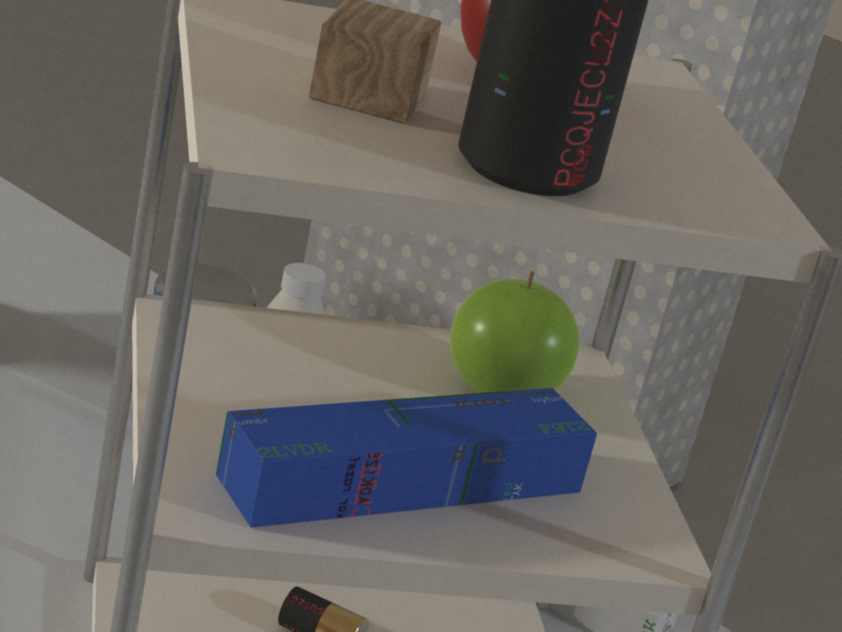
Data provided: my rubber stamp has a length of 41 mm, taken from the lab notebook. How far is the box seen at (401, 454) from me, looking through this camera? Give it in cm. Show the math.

Real span ≈ 19.7 cm
Opposite edges: (216, 470), (594, 443)
Span in pixels = sqrt((594 - 216)^2 + (470 - 443)^2) = 379 px
Focal length ≈ 1780 px
Distance = focal length * real span / span in pixels = 1780 * 19.7 / 379 = 92.5 cm
